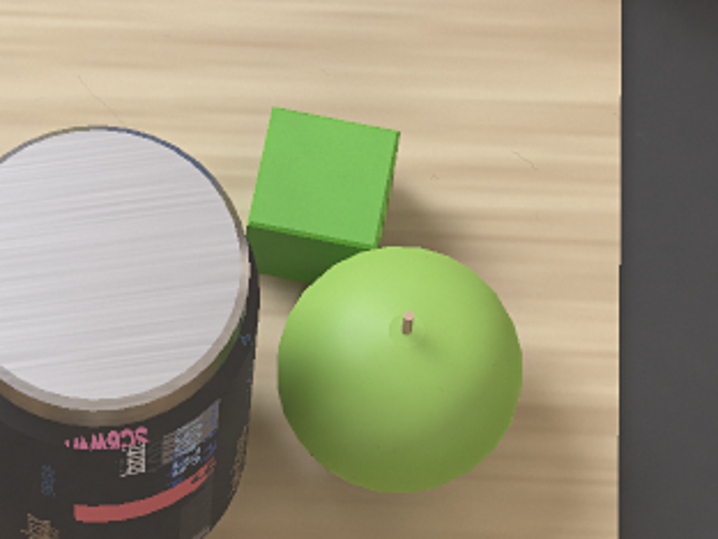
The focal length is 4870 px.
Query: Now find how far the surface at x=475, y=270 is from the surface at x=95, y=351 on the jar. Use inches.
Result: 6.8 inches.
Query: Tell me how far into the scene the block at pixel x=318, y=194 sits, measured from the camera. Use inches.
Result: 47.5 inches.
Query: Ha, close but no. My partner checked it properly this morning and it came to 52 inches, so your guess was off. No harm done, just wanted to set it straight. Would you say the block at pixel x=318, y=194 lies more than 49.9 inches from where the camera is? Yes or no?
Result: Yes.
